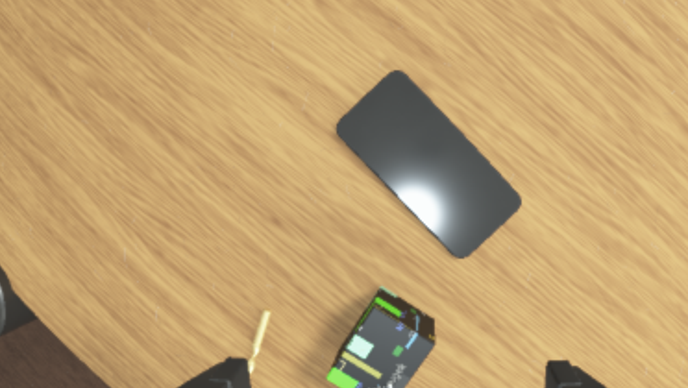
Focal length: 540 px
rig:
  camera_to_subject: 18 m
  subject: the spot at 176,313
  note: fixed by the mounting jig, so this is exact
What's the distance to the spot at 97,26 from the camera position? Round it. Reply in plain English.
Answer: Estimated at 18 inches.
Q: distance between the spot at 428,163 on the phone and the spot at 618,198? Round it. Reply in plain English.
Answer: Around 6 inches, point to point.
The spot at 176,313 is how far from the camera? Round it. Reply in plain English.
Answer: About 18 inches, going by the photo. Is 18 m a typo?
